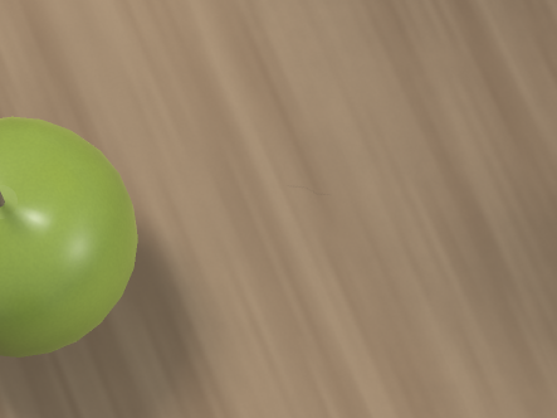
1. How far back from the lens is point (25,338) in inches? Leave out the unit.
20
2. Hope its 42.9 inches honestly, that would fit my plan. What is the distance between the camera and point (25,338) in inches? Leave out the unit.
20
